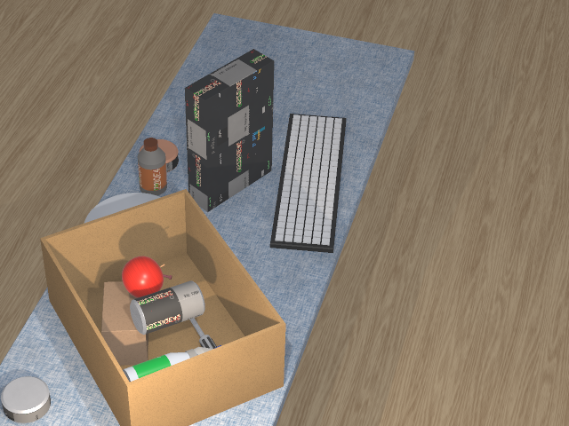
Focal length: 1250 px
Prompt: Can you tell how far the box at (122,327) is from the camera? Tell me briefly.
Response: Roughly 2.27 m.

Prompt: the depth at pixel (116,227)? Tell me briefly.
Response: Maybe 2.4 m.

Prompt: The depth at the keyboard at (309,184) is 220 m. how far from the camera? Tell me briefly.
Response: 220 m can't be right. It looks like about 2.69 m.

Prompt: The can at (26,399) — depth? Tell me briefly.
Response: The camera is 2.22 m from the can at (26,399).

